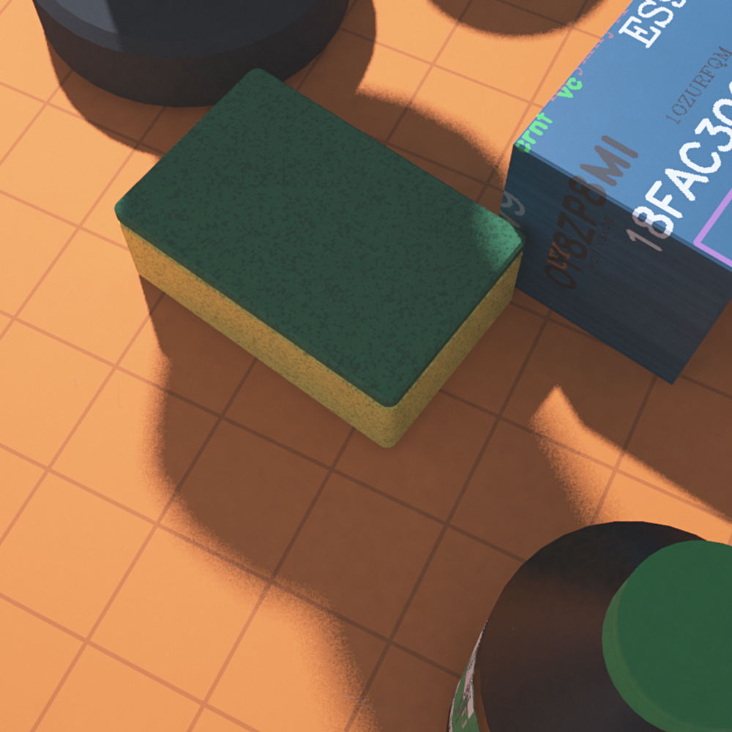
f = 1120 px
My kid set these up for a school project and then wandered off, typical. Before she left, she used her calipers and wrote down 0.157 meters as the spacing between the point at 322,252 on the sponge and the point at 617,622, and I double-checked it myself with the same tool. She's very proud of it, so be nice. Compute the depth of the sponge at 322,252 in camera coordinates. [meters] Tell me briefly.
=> 0.287 meters.
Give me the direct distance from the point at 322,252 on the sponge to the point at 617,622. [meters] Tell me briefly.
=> From what you told me, 0.157 meters.
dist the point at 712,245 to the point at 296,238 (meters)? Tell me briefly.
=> It comes to 0.103 meters.
